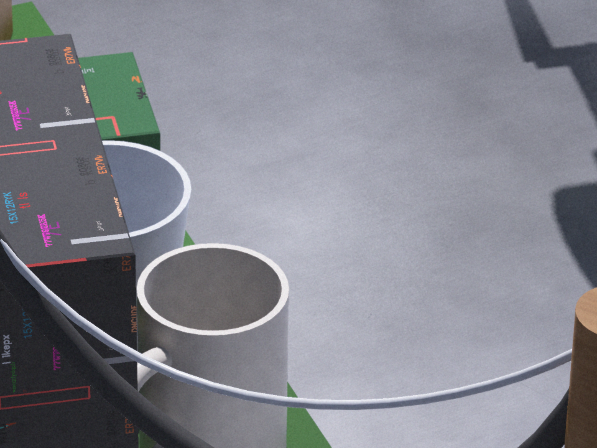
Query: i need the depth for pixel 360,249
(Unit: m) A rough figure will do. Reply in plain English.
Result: Its depth is about 1.6 m.
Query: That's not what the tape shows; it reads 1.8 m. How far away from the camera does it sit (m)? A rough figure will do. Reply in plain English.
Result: The answer is 1.8 m.
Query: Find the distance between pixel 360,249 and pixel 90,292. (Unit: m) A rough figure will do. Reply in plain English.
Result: I get 0.4 m.
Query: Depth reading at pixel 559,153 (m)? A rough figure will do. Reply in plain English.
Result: Depth: 1.9 m.
